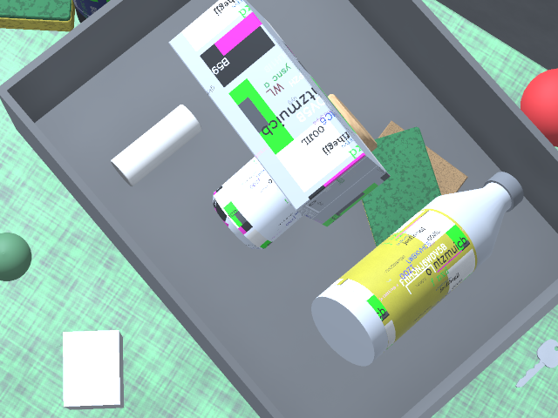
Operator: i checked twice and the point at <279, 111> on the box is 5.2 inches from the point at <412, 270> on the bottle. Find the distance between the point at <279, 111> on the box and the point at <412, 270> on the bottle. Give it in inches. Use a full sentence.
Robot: The straight-line distance between the point at <279, 111> on the box and the point at <412, 270> on the bottle is 5.2 inches.
